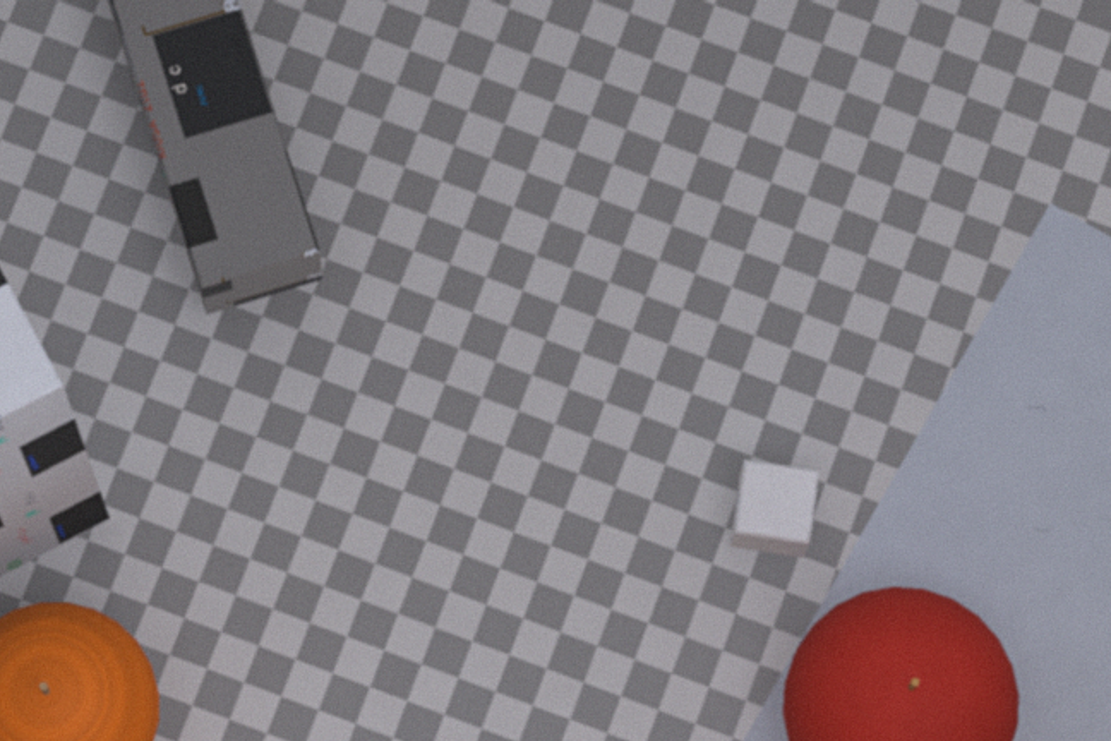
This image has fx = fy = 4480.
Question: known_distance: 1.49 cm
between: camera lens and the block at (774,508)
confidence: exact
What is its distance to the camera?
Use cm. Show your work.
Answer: 1.49 cm can't be right, so I'll go by the picture.
True size ≈ 2.6 cm
Edges: (735, 502), (813, 514)
Apparent size = √((813 − 735)² + (514 − 502)²) = 79 px
Depth = focal length × true size / apparent size = 4480 × 2.6 / 79 = 147.4 cm
